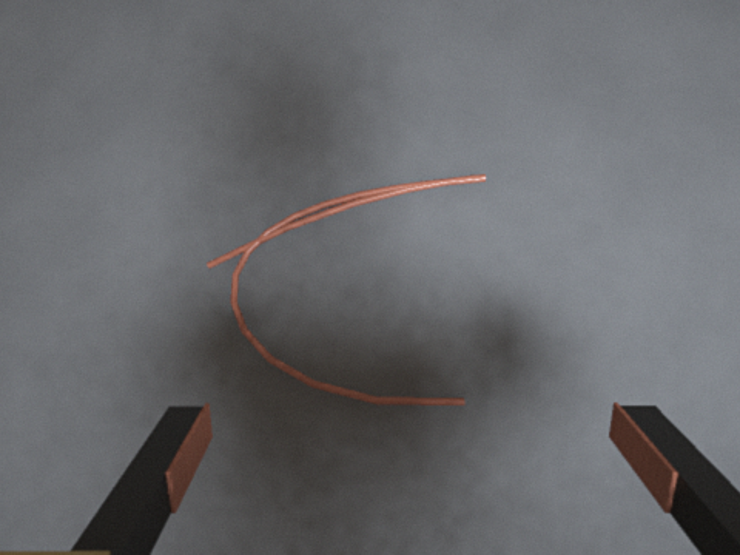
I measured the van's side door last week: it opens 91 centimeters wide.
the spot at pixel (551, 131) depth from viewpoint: 27 centimeters
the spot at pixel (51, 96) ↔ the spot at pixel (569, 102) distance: 30 centimeters
